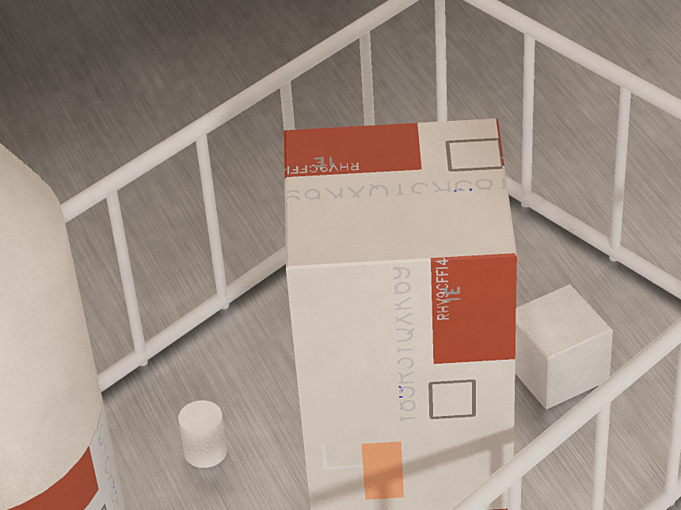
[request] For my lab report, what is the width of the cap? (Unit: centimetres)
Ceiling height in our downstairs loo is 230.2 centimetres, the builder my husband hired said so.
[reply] Around 1.8 centimetres.
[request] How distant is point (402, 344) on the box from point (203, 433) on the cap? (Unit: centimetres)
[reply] Around 16.7 centimetres.
